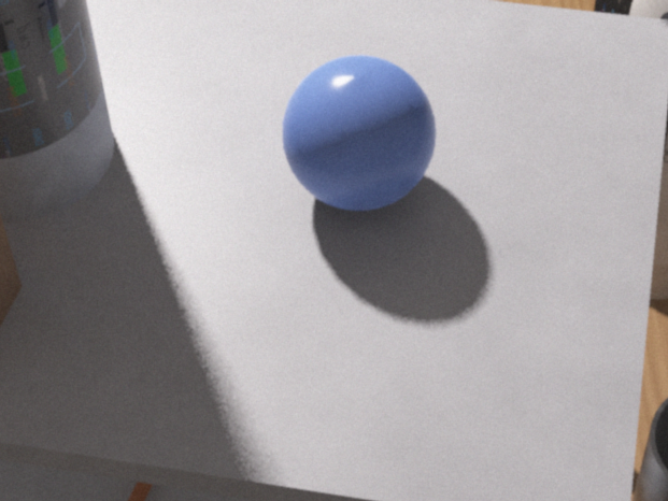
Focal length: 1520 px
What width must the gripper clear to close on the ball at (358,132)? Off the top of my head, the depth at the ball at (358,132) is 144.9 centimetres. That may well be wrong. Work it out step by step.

Depth ~ 64.5 cm
Opposite edges: (282, 132), (435, 132)
Size in the image = 435 - 282 = 153 px
Actual size = depth * size in the image / focal length = 64.5 * 153 / 1520 = 6.5 cm
